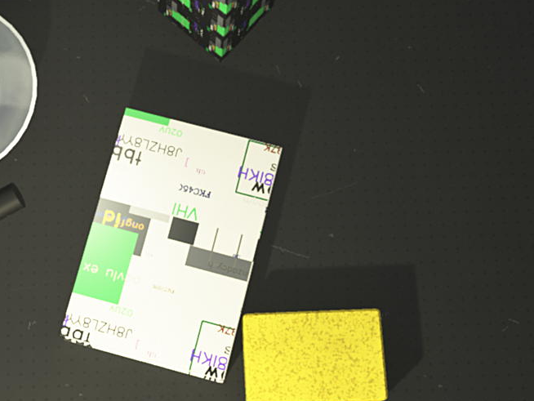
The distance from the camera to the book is 100.2 cm.
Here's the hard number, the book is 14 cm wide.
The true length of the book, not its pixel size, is 20.6 cm.
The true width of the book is 14 cm.
